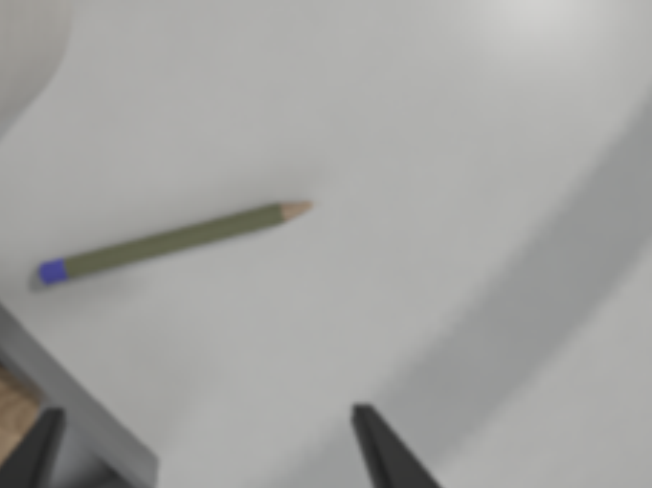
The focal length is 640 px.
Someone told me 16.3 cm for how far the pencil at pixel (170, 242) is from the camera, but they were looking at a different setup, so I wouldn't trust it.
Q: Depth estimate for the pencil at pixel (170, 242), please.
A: 21.2 cm
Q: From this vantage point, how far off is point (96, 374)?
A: 23.5 cm
